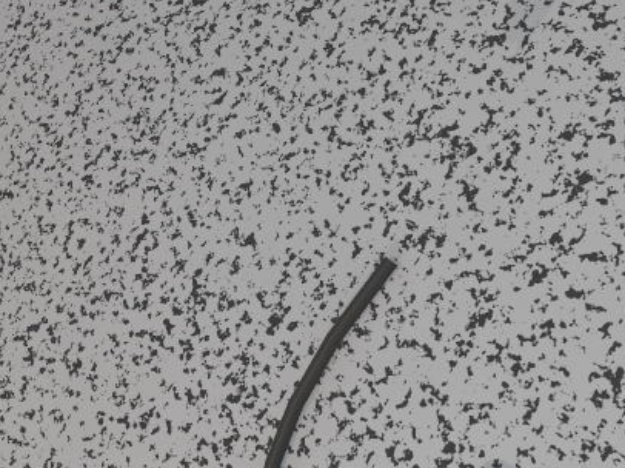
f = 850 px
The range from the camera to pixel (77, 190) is 36.5 cm.
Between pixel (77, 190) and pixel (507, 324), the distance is 19.4 cm.
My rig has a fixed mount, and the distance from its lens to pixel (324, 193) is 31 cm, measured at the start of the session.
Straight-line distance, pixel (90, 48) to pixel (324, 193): 14.6 cm.
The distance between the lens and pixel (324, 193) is 31 cm.
